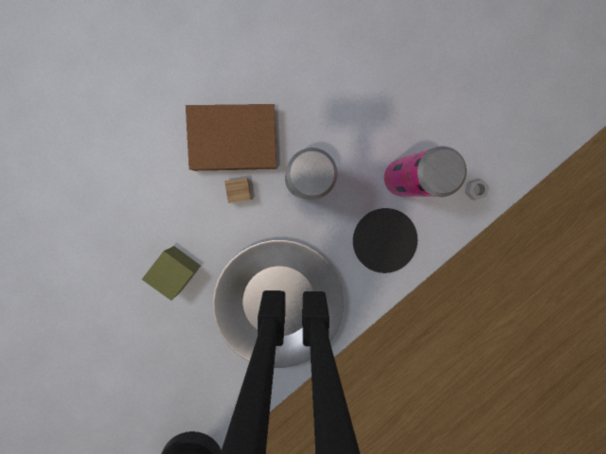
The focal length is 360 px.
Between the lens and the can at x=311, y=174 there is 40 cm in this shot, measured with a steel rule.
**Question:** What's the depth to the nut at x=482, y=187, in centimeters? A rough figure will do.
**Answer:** 55 cm

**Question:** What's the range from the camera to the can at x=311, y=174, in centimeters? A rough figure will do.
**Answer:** 40 cm

